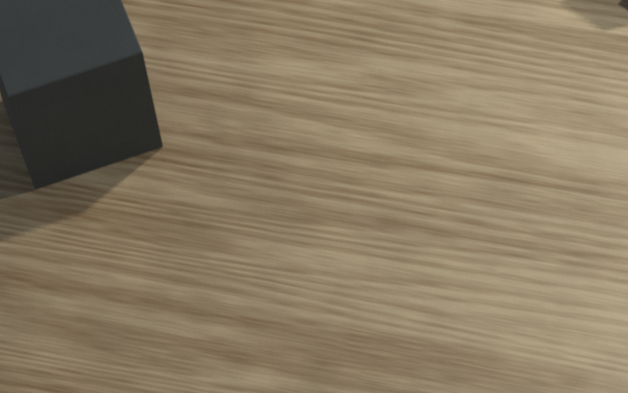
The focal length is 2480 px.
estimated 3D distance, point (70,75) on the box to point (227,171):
0.4 feet.
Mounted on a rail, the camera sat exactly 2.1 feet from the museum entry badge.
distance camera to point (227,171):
4.9 feet.
